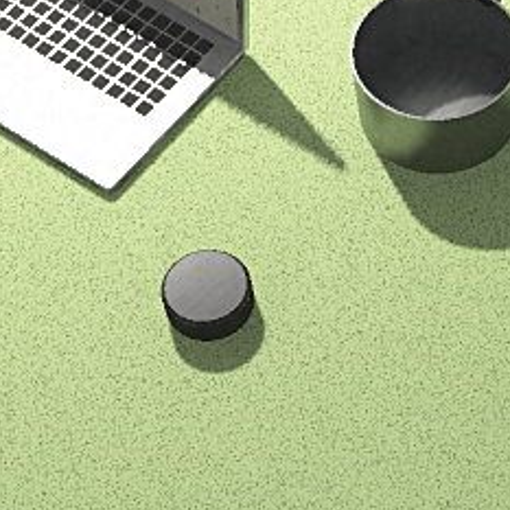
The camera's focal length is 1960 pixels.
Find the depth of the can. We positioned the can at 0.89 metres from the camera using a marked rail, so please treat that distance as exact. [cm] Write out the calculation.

Depth ≈ 89.0 cm (as stated)
Answer: 89.0 cm
